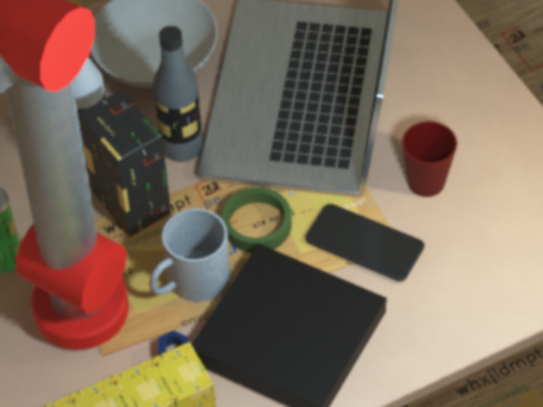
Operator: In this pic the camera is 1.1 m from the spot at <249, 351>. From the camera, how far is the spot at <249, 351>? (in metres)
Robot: 1.1
